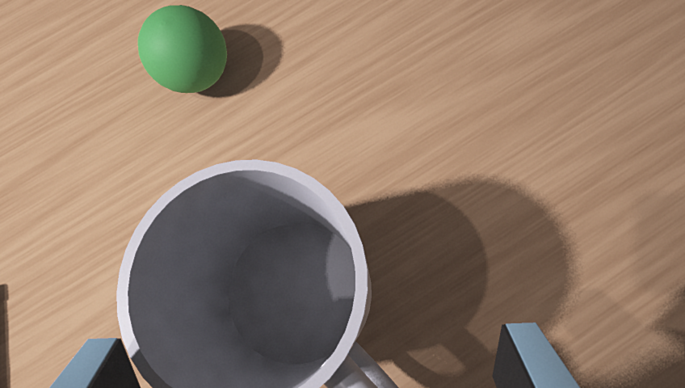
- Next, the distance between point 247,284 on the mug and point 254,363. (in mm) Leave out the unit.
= 36
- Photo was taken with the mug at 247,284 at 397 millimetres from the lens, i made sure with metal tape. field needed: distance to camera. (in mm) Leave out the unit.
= 397
